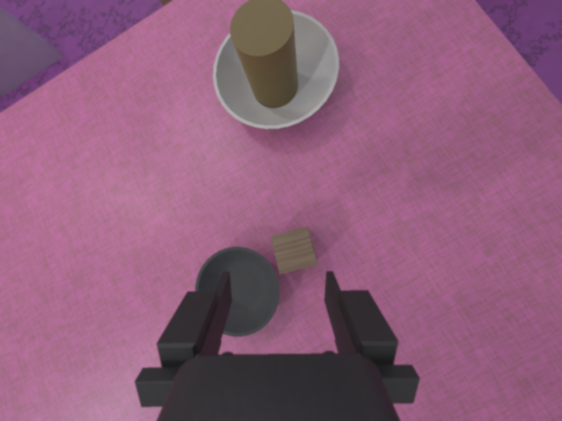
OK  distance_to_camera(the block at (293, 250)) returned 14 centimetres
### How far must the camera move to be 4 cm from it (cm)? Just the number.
10

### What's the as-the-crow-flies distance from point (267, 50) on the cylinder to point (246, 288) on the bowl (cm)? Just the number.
14.9

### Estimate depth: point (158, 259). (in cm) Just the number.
17.6

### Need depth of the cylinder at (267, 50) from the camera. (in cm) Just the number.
12.2

